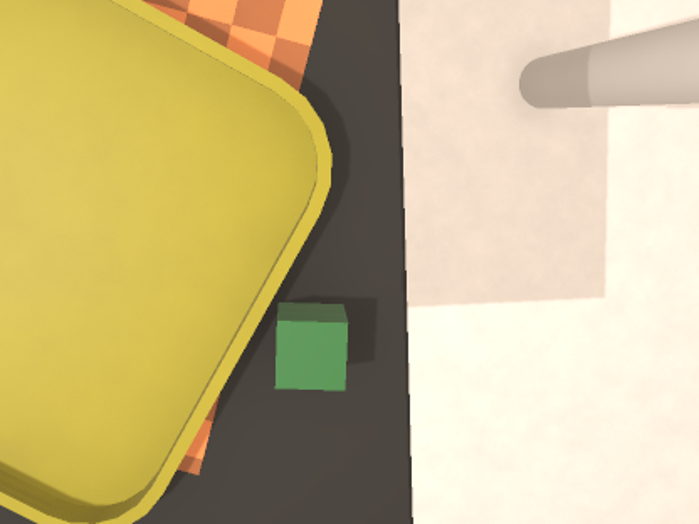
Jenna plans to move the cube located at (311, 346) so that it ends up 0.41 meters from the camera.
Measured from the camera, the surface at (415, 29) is 1.22 meters away.
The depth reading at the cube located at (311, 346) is 0.31 meters.
